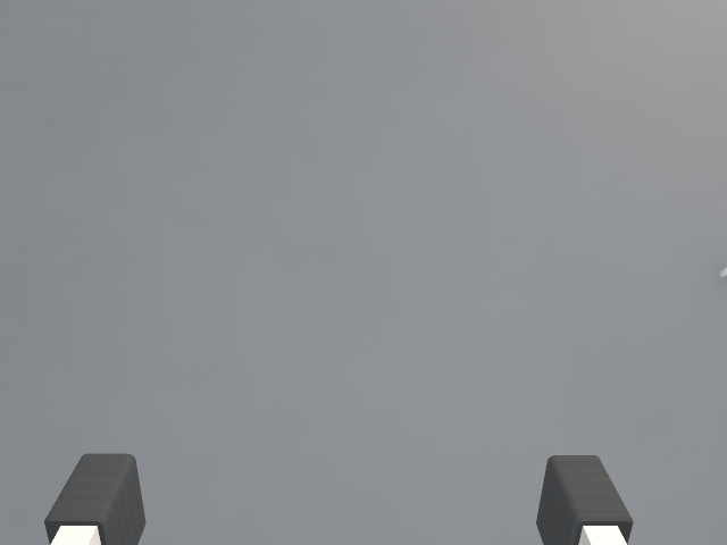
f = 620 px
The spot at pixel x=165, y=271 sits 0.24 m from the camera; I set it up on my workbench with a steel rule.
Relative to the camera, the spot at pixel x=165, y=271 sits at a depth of 0.24 m.
